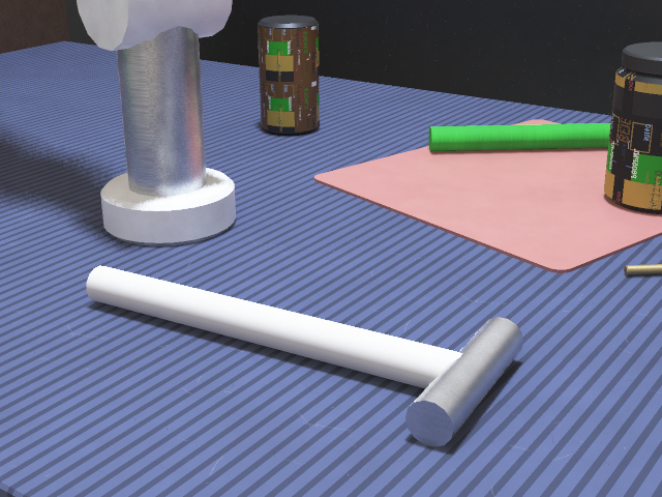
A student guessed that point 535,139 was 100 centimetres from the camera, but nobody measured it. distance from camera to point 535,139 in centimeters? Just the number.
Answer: 98.3
